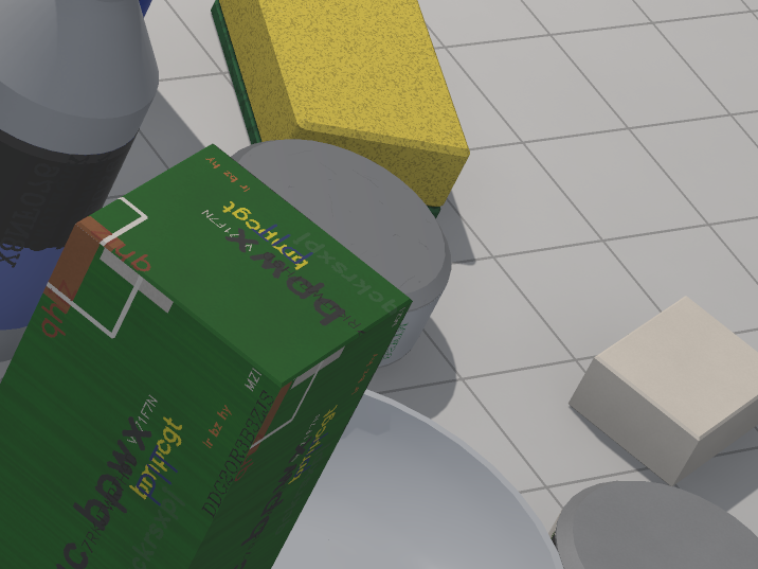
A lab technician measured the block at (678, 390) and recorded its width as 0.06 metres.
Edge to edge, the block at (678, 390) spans 0.06 metres.
